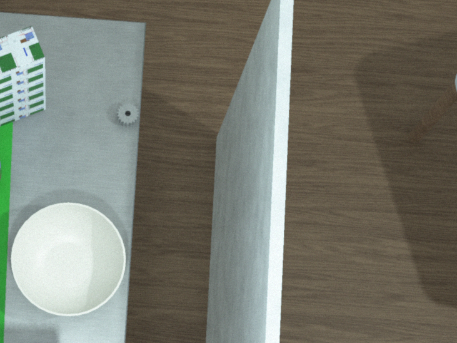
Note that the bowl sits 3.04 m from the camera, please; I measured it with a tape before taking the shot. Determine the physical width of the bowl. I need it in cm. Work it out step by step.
Depth ≈ 304.0 cm (from the question)
Edges: (11, 259), (125, 259)
Span in the image = 125 - 11 = 114 px
Focal length ≈ 1670 px
Real span = depth * span in the image / focal length = 304.0 * 114 / 1670 = 20.8 cm
